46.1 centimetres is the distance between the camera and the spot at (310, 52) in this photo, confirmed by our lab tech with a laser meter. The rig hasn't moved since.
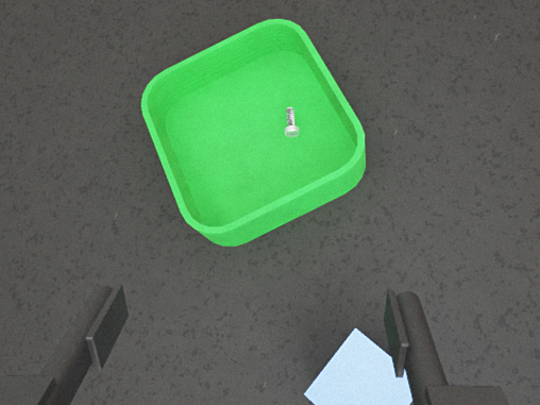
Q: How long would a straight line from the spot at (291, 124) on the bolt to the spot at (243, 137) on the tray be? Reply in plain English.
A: 5.5 centimetres
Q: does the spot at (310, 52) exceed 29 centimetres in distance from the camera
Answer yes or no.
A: Yes
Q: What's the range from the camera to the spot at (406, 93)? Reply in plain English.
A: The depth is 47.6 centimetres.
